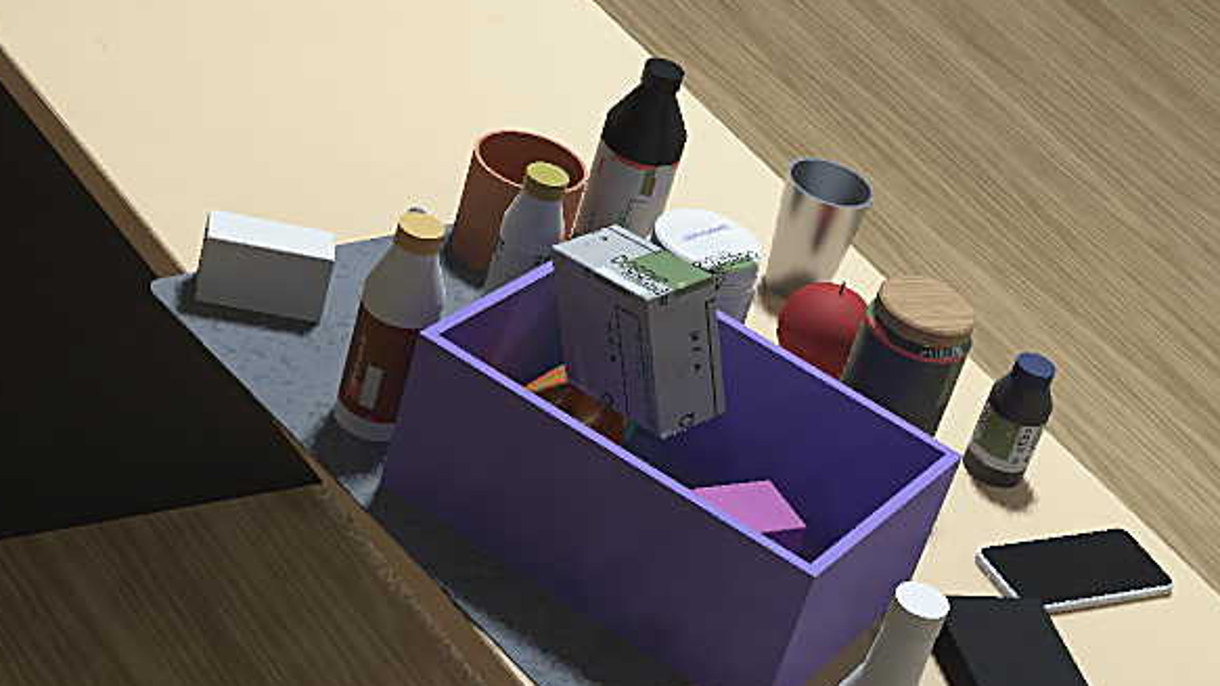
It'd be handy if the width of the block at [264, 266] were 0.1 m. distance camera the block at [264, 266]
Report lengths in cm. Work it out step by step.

Actual size ≈ 8.6 cm
Edge pixels: (202, 254), (329, 278)
Size in pixels = √((329 − 202)² + (278 − 254)²) = 129 px
Focal length ≈ 2710 px
Depth = focal length × actual size ÷ size in pixels = 2710 × 8.6 ÷ 129 = 180.7 cm
